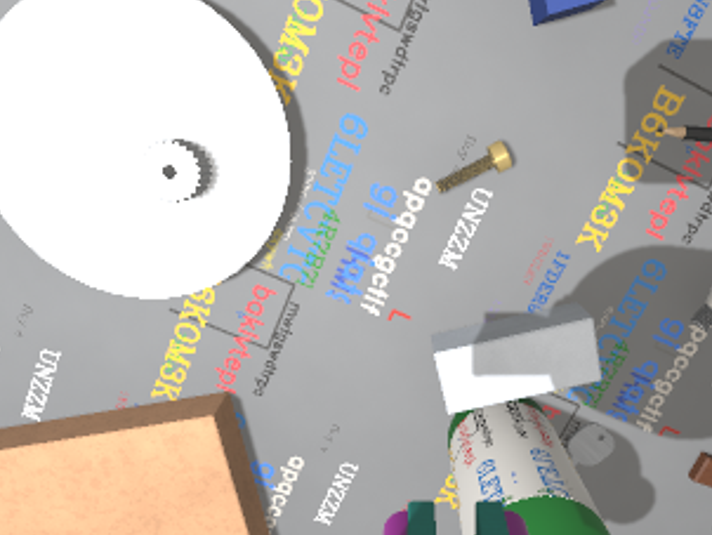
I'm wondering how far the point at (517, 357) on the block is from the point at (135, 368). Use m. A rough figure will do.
Roughly 0.22 metres in a straight line.

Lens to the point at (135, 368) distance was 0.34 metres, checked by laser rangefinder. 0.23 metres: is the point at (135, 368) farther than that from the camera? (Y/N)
Y.

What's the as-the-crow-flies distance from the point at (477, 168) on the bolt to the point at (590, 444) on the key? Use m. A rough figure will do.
0.18 metres

